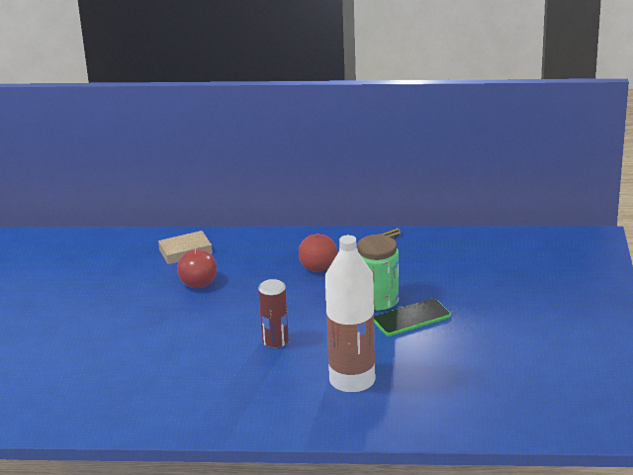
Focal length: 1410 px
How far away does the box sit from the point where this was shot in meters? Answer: 3.11 m.
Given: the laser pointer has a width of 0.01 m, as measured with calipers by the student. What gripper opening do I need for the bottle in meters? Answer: 0.09 m.
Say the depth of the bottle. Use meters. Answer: 2.59 m.
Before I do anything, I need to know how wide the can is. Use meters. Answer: 0.05 m.
